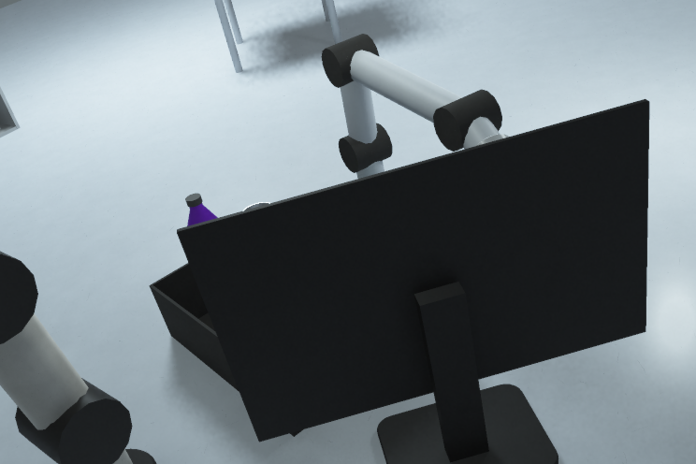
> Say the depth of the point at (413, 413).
I'd estimate 1068mm.
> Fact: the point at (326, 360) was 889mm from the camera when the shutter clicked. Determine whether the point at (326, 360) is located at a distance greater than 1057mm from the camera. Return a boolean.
False
